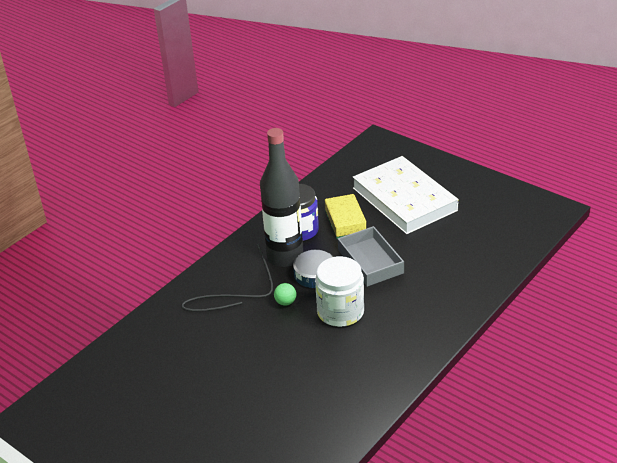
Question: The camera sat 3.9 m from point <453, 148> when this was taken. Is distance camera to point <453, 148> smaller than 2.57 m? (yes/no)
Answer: No

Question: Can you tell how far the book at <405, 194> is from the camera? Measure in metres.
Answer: 2.12 m

